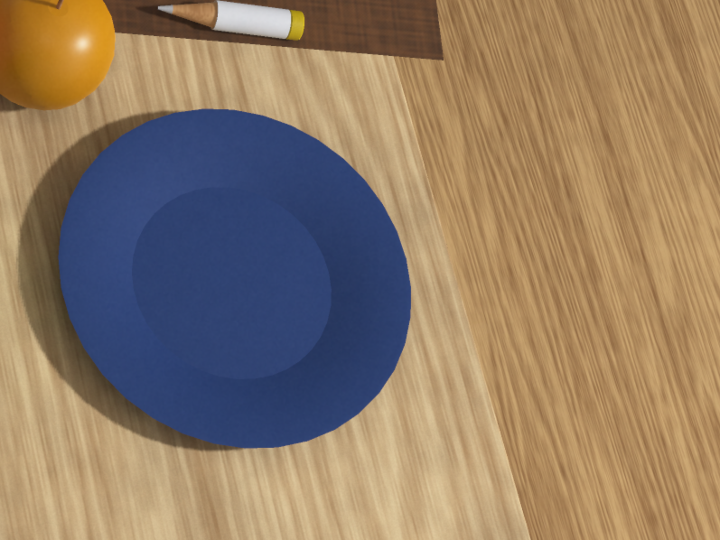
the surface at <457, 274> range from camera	228 cm
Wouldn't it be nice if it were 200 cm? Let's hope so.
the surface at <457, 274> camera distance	228 cm
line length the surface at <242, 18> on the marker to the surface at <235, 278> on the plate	16 cm
